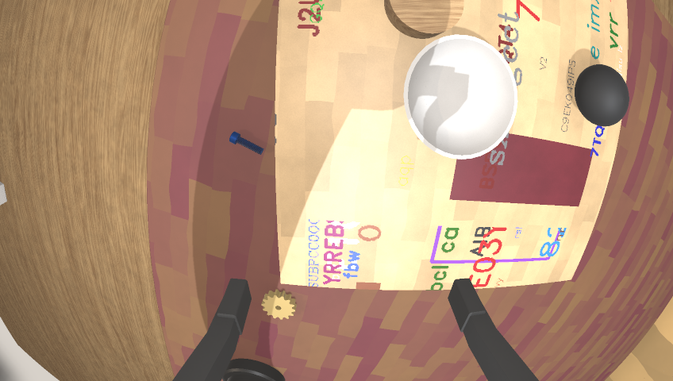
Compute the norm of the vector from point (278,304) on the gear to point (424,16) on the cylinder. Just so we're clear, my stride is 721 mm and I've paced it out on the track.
Somewhere around 281 mm.
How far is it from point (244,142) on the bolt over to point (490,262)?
257 mm or so.
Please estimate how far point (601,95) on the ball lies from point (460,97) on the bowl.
It comes to 124 mm.
